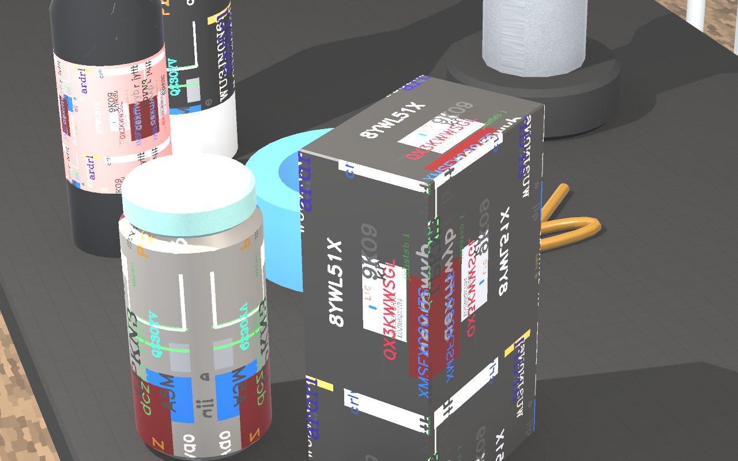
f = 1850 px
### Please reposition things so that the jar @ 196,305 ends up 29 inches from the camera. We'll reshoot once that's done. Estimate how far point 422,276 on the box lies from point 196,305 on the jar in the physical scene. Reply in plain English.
Looks like 4.6 inches.

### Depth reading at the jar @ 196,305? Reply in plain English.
Depth: 31.7 inches.

